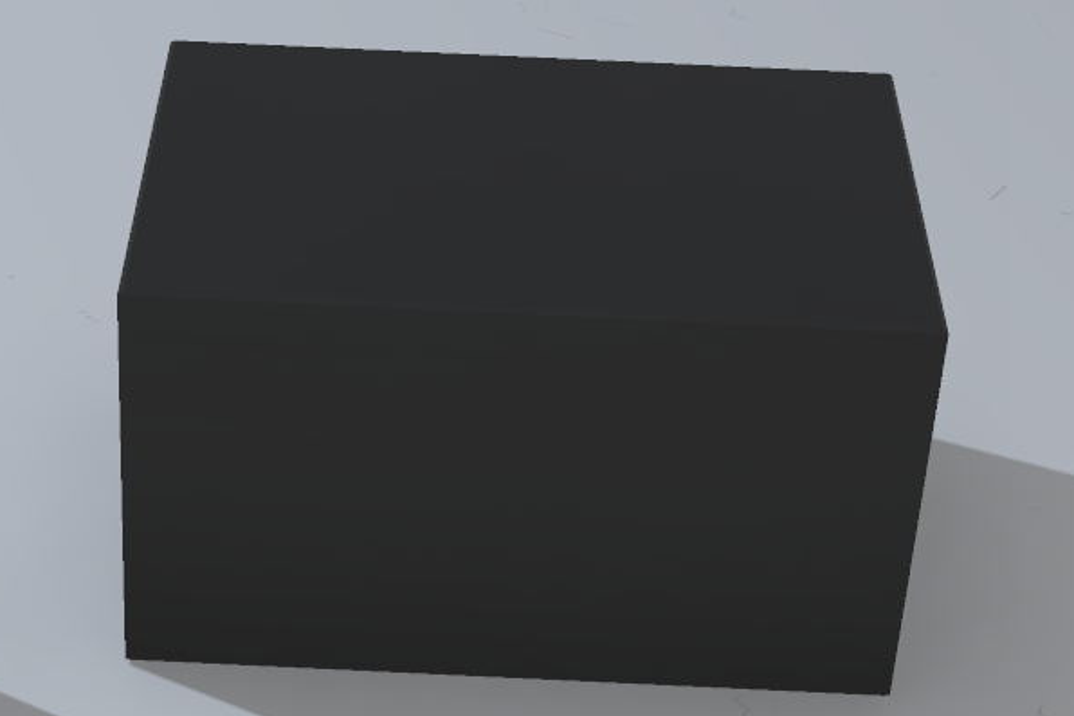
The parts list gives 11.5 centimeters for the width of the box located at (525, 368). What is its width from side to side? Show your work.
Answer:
Physical size = 11.5 cm (as stated)
No estimate is needed, so the answer is 11.5 cm.
